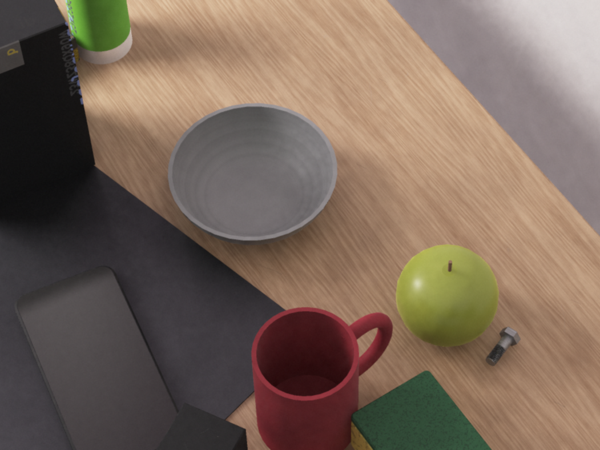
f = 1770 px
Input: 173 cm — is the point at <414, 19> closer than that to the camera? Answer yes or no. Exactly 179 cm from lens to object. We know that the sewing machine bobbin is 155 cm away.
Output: No
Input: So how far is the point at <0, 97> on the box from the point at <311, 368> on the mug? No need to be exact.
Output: 30 cm
